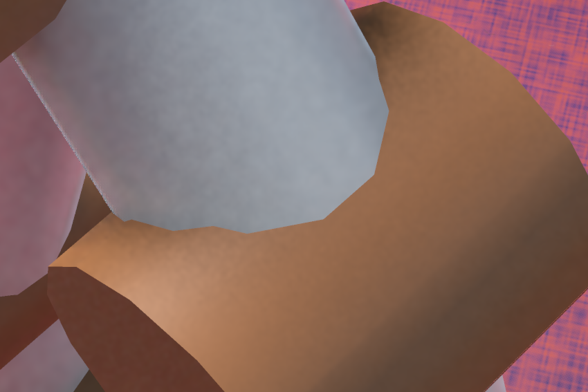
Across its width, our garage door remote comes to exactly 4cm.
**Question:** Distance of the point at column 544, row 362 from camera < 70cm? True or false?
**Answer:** false

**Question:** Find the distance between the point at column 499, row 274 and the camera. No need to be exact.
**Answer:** 47cm, roughly.

